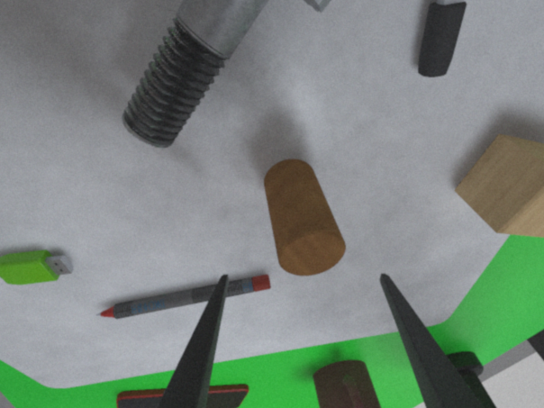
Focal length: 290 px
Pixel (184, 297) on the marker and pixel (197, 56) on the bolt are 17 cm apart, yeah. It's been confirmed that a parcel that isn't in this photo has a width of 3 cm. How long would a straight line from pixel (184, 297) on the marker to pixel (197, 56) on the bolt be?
17 cm.

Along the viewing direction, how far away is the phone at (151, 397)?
33 cm.

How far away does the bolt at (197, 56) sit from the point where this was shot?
9 cm.

